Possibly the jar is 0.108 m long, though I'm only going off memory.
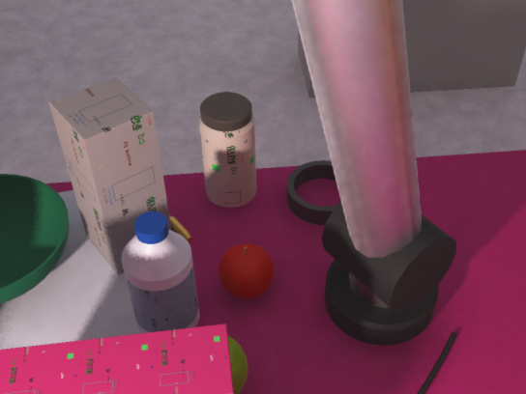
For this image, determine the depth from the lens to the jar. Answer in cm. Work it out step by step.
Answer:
True span ≈ 14.0 cm
Opposite edges: (226, 92), (229, 206)
Span in pixels = sqrt((229 - 226)^2 + (206 - 92)^2) = 114 px
Focal length ≈ 710 px
Distance = focal length * true span / span in pixels = 710 * 14.0 / 114 = 87.2 cm
